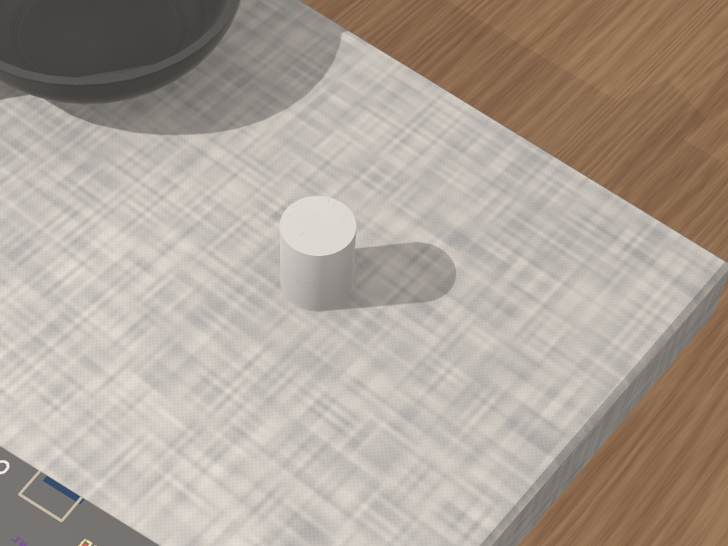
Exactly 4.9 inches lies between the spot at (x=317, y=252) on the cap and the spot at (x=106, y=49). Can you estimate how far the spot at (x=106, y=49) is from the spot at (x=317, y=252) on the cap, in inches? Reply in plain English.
The distance from the spot at (x=317, y=252) on the cap to the spot at (x=106, y=49) is 4.9 inches.
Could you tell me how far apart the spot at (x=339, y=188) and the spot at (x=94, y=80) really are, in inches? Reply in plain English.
From the spot at (x=339, y=188) to the spot at (x=94, y=80) it is 3.2 inches.
